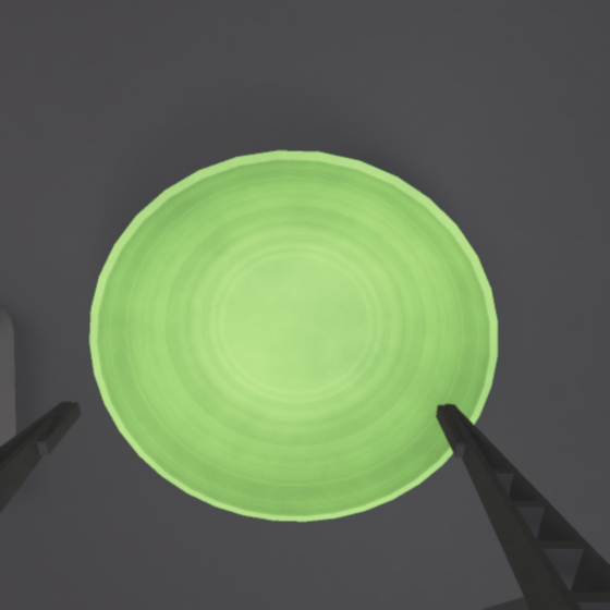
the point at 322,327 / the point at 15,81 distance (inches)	7
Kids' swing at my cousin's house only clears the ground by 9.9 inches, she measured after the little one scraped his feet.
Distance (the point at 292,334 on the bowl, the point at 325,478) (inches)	3
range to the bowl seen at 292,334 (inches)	9
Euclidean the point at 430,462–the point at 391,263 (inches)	4
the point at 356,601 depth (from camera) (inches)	12
